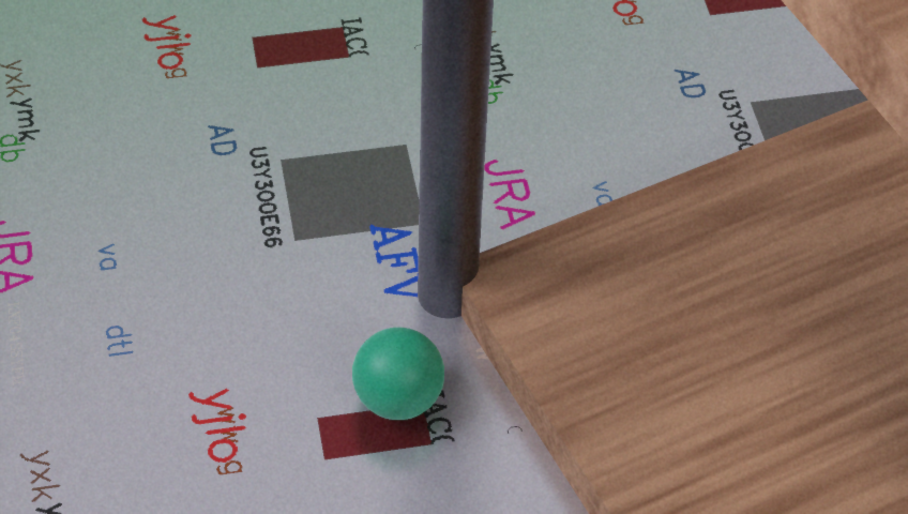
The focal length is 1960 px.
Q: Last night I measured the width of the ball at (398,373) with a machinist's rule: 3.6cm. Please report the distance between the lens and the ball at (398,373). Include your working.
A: Physical size = 3.6 cm, as given
Edges: (352, 373), (443, 373)
Apparent size = 443 - 352 = 91 px
Distance from the camera = focal length * physical size / apparent size = 1960 * 3.6 / 91 = 77.5 cm
